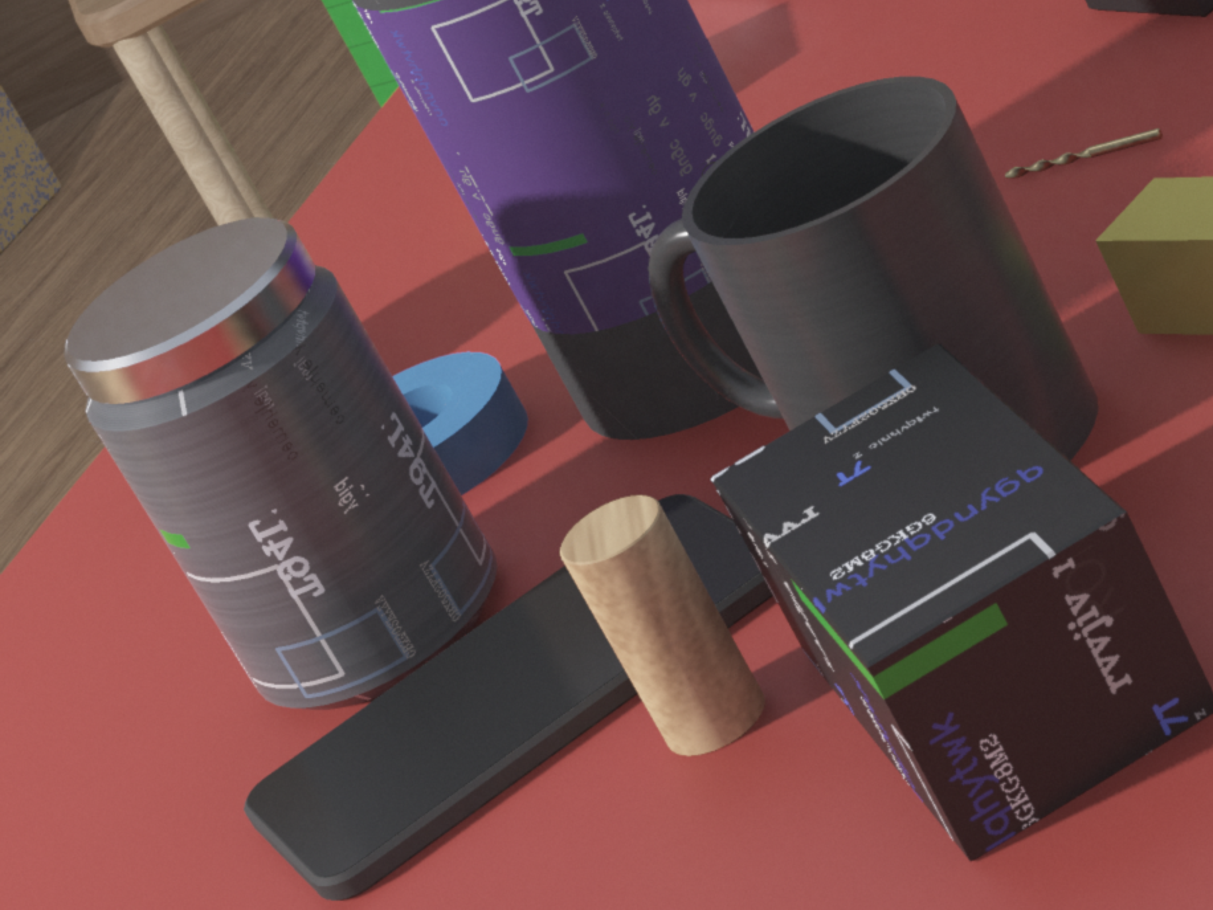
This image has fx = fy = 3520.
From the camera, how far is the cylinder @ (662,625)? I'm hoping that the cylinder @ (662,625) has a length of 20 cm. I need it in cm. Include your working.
True span ≈ 6.9 cm
Endpoints: (598, 509), (727, 744)
Span in the image = sqrt((727 - 598)^2 + (744 - 509)^2) = 268 px
Distance = focal length * true span / span in the image = 3520 * 6.9 / 268 = 90.6 cm
